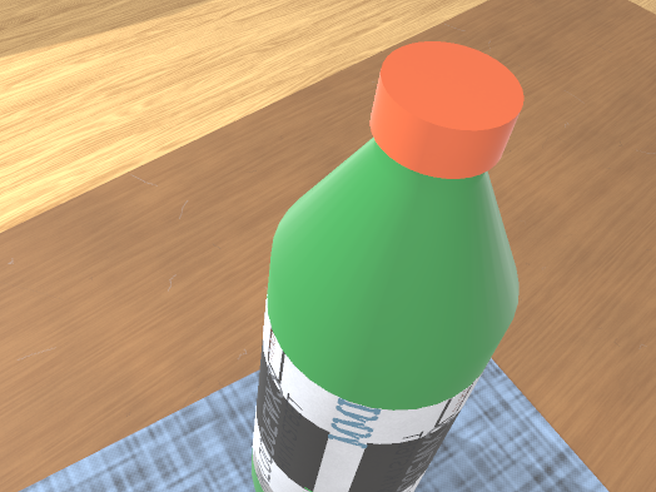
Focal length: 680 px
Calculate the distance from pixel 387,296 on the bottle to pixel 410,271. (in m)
0.008 m.
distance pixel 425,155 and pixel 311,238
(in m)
0.041 m.
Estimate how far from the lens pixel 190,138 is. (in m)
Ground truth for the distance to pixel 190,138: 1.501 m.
1.501 m.
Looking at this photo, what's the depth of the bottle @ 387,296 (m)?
0.156 m.
